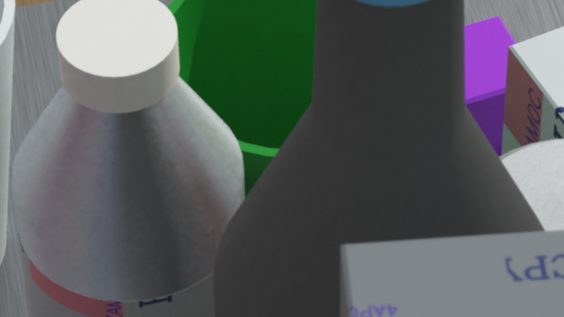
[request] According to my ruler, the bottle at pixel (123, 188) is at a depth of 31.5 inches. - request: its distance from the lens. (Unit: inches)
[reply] 31.5 inches from the camera.
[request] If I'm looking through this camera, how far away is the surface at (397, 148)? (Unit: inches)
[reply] 25.4 inches.
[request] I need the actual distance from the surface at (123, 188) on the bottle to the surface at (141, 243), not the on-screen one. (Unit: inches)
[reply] Straight line: 0.7 inches.
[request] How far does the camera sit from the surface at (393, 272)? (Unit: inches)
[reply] That's 21.3 inches.
